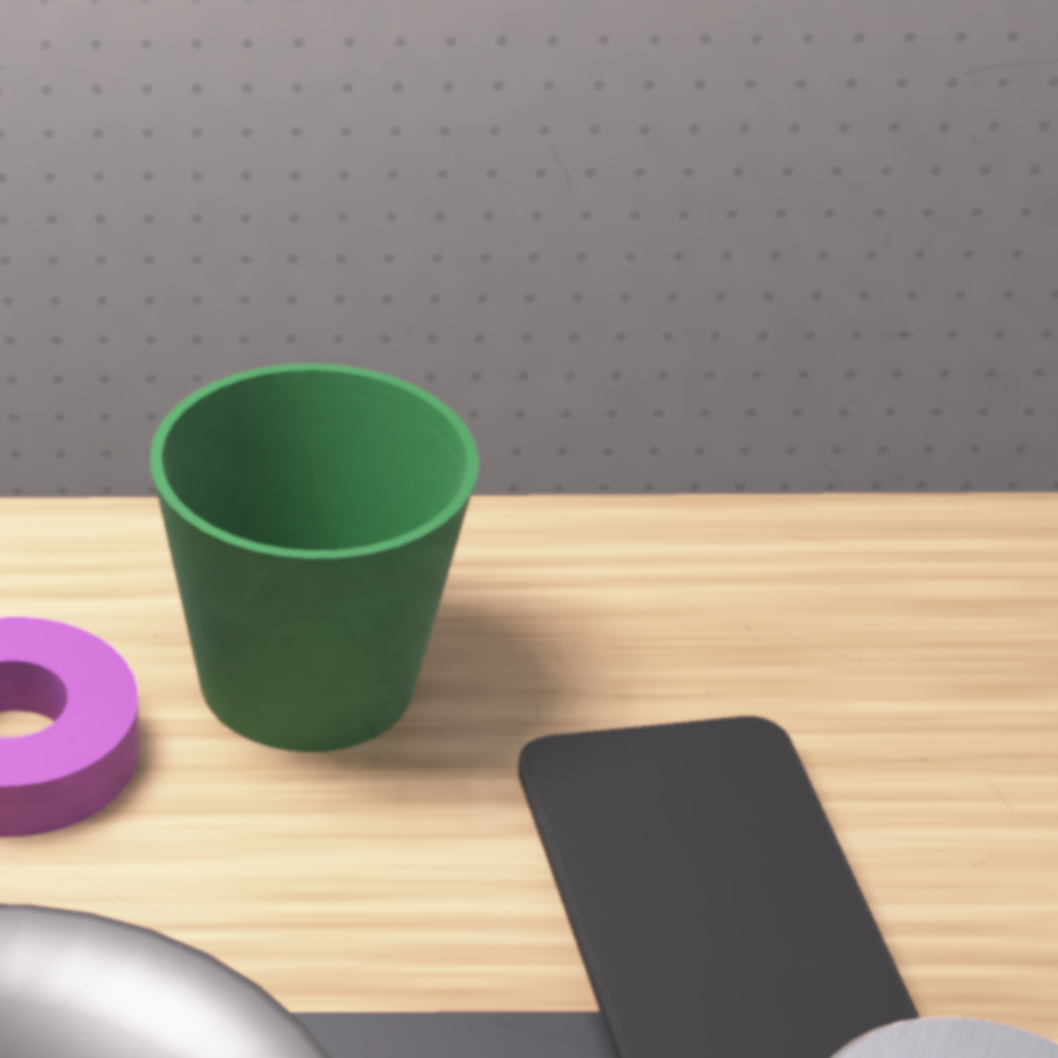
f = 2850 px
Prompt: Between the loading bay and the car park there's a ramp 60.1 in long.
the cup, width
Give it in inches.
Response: 3.1

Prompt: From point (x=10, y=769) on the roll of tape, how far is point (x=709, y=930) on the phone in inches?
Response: 7.3

